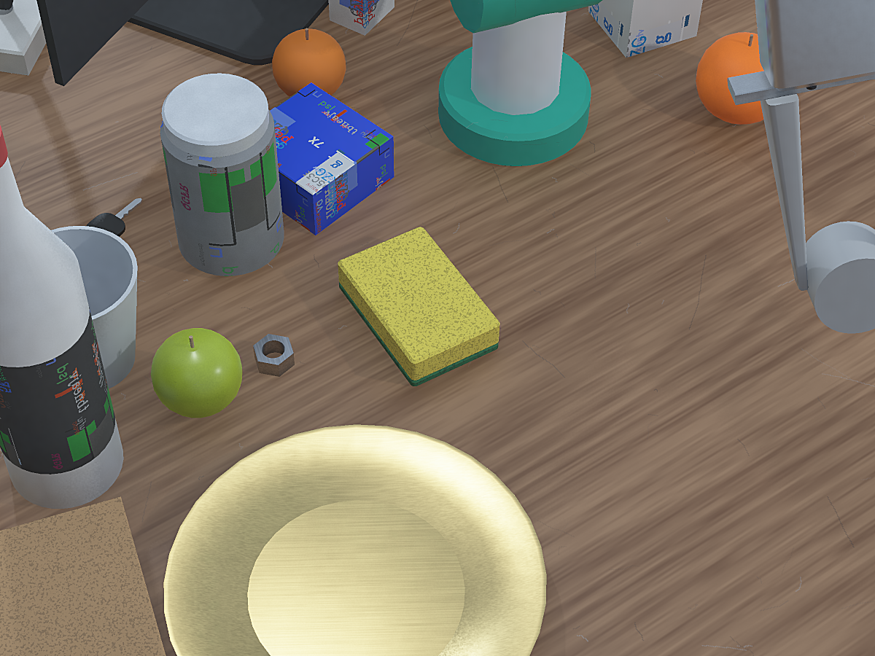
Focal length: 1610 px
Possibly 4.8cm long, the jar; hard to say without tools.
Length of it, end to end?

15cm

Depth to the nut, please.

114cm

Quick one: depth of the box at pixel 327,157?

120.8cm

